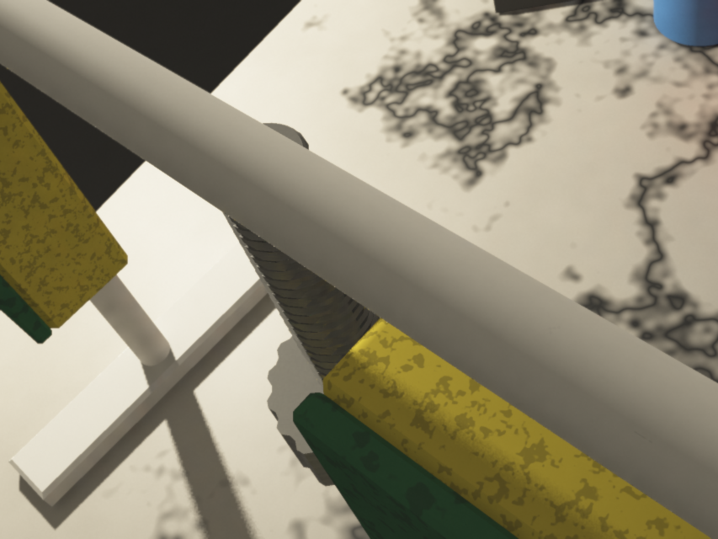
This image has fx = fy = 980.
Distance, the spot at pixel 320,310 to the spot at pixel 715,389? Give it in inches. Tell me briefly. 4 inches or so.
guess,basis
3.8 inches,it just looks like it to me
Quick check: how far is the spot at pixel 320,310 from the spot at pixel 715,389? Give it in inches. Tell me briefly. 4 inches
